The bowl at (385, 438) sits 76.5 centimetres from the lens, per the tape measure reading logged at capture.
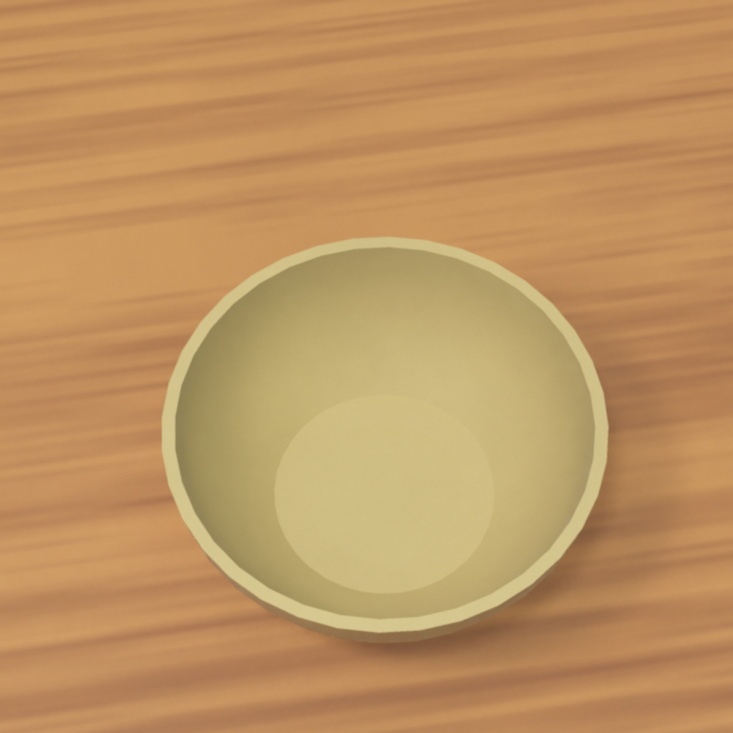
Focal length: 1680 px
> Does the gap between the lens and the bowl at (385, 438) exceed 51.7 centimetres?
Yes
